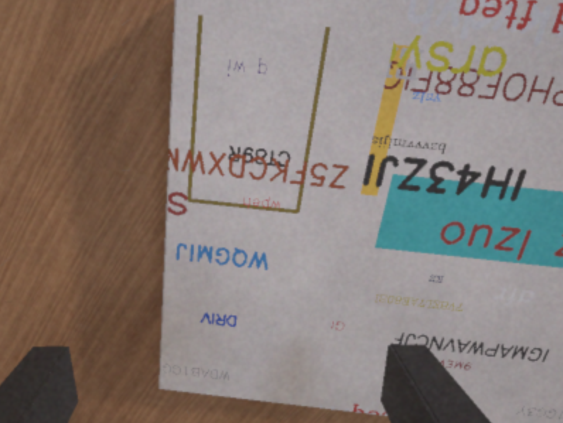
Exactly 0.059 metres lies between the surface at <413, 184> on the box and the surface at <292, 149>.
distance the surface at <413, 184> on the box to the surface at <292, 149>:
0.059 metres
